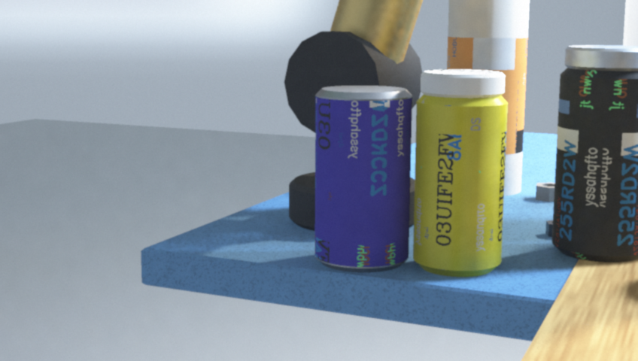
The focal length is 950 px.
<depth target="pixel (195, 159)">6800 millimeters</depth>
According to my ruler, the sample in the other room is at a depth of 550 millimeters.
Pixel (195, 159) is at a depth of 6800 millimeters.
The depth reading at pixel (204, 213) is 4986 millimeters.
